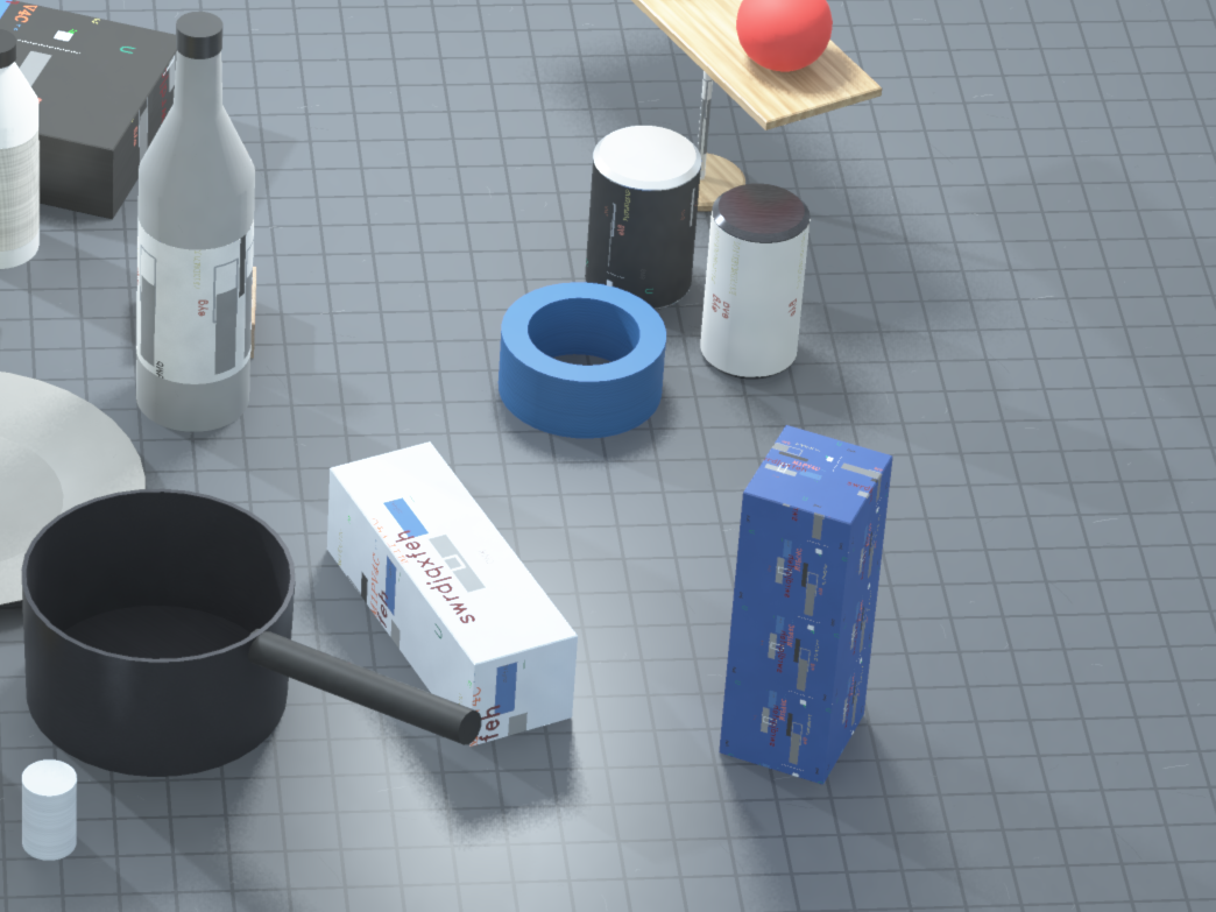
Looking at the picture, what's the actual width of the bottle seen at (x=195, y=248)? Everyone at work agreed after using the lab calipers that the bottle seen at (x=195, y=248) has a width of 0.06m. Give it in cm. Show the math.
Actual span ≈ 6.0 cm (given)
No estimate is needed, so the answer is 6.0 cm.
